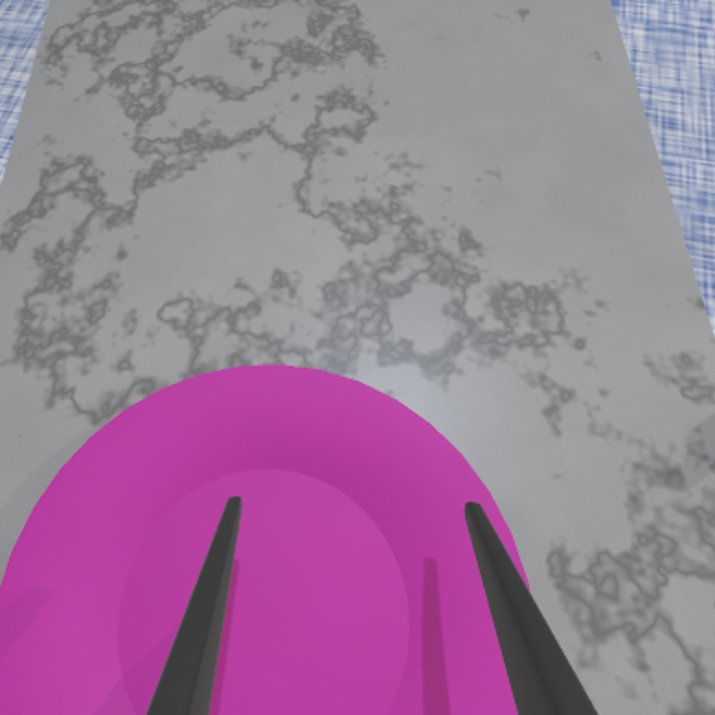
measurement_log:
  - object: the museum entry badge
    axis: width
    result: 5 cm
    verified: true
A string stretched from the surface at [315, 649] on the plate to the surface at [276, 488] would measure 6 cm.
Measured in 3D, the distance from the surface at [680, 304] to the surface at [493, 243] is 8 cm.
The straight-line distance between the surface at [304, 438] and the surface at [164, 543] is 6 cm.
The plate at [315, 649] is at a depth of 17 cm.
